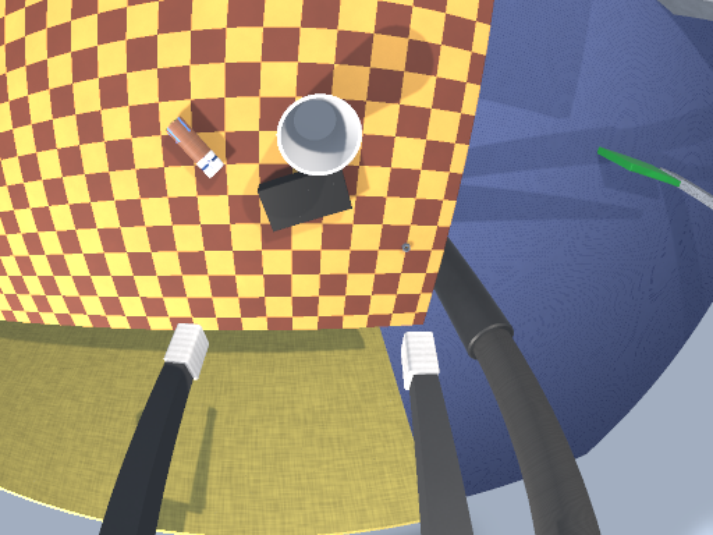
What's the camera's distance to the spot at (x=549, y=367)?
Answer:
The spot at (x=549, y=367) sits about 216.7 cm away.
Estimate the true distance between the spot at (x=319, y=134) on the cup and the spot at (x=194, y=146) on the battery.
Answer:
That's roughly 12.8 cm.
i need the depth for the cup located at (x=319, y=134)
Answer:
It's about 33.6 cm away.
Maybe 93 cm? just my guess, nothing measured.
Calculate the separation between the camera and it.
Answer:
Maybe 33.6 cm.
